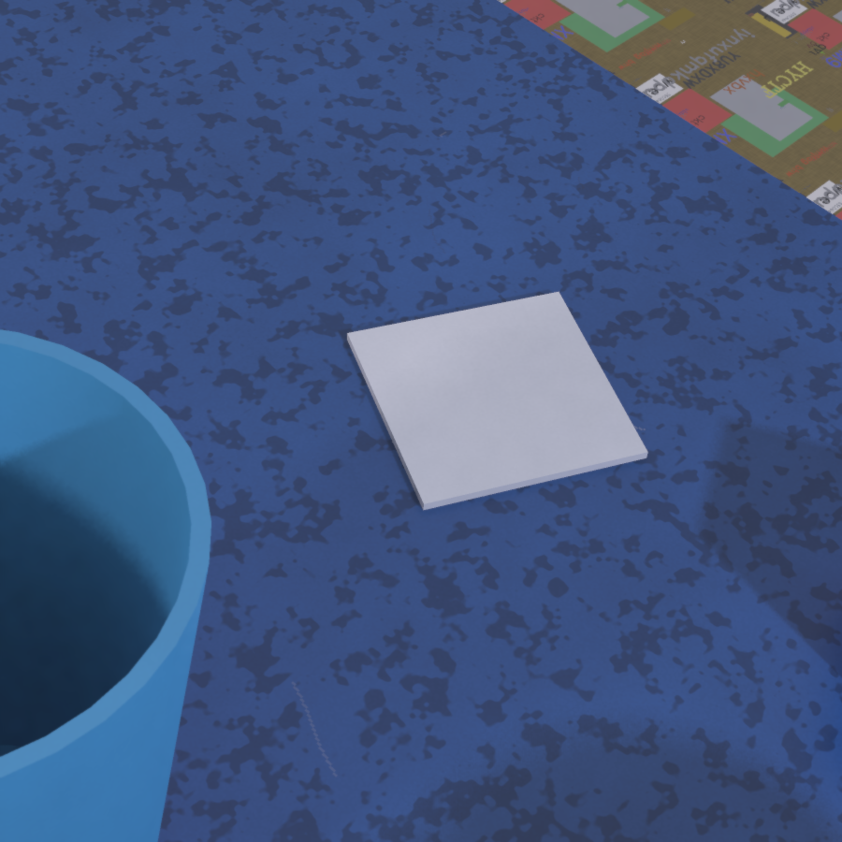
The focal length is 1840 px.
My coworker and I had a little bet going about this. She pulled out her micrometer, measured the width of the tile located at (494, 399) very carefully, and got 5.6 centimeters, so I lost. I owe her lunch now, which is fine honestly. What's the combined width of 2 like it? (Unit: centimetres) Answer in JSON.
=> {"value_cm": 11.2}
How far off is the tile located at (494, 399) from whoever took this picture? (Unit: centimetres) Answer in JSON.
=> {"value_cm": 44}
